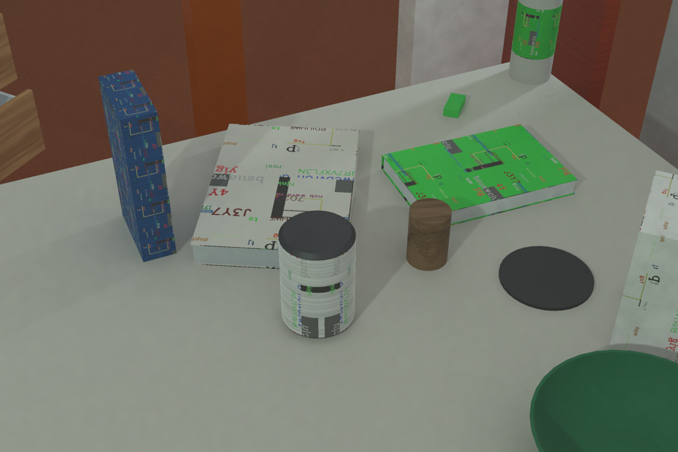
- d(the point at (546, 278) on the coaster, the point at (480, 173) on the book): 17.8 cm
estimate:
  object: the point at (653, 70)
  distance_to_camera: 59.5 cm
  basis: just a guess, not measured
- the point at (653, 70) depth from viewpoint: 303.1 cm
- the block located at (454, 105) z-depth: 125.1 cm
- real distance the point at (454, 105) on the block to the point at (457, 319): 40.1 cm
